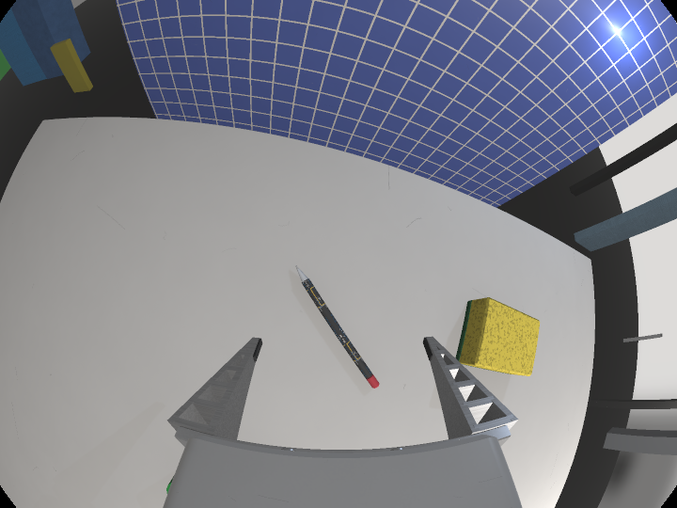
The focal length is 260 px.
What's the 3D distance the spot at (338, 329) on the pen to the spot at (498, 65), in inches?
18.8
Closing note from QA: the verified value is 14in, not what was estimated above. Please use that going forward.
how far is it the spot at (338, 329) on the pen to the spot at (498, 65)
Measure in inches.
14
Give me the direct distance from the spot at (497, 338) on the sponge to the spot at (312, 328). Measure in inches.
5.1
